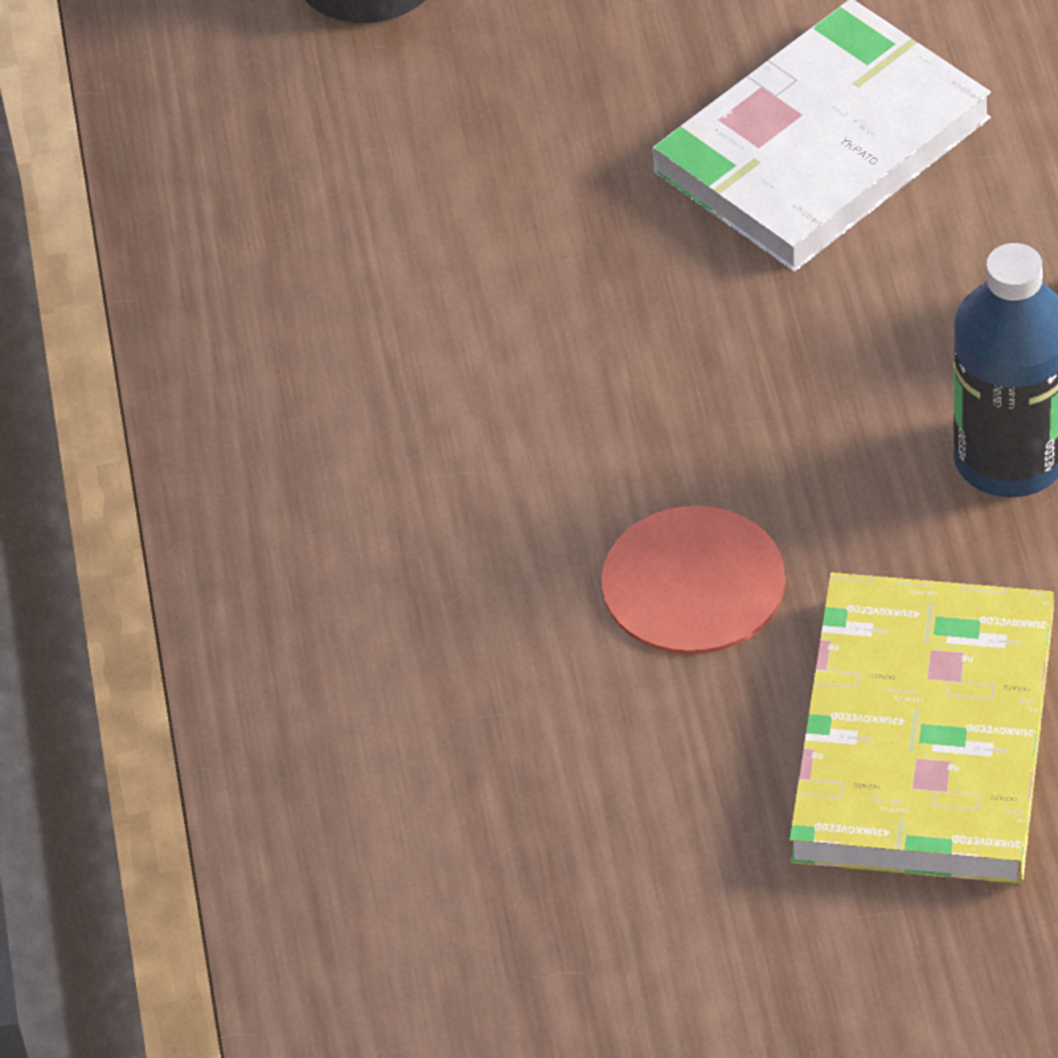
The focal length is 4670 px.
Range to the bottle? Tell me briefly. Somewhere near 257 centimetres.
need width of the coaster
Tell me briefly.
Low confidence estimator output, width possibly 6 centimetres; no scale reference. About 10 centimetres.
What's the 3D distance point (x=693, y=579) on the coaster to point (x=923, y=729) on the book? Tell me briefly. They're about 17 centimetres apart.
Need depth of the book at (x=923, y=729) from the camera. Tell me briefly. Its depth is about 252 centimetres.
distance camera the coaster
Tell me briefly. Depth: 261 centimetres.
